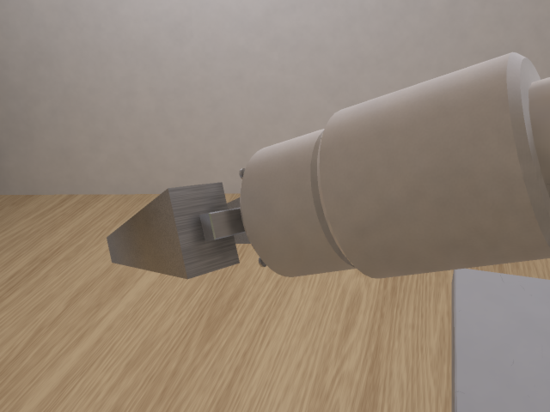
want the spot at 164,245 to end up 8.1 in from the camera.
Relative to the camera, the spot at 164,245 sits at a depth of 8.6 in.
